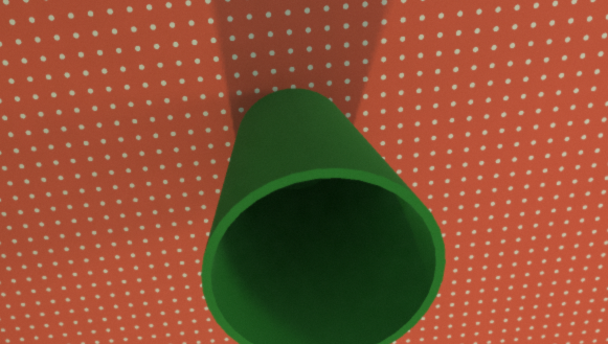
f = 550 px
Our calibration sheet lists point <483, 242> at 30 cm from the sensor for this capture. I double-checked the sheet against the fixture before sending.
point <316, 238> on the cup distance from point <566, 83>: 13.6 cm
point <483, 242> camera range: 30 cm
